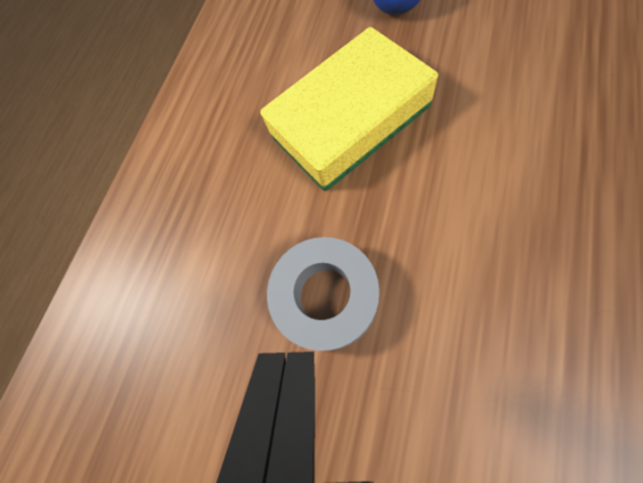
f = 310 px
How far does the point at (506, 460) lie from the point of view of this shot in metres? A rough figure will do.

0.15

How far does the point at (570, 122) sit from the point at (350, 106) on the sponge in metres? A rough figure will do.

0.14

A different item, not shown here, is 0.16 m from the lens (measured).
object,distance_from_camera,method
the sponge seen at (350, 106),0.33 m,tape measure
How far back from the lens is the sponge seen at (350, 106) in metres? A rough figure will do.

0.33

